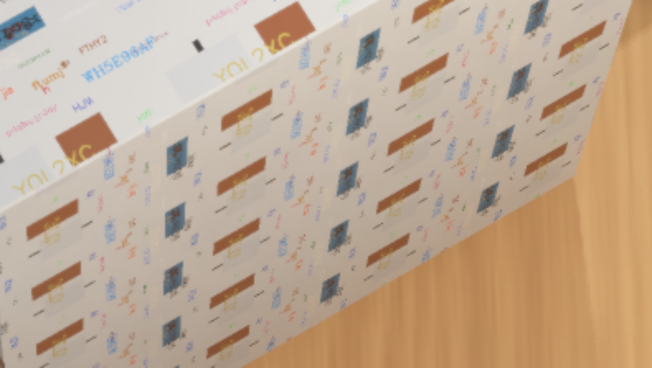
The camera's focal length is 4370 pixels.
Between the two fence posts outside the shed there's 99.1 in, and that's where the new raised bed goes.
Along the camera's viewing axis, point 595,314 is 53.3 in out.
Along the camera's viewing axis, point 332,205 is 48.3 in out.
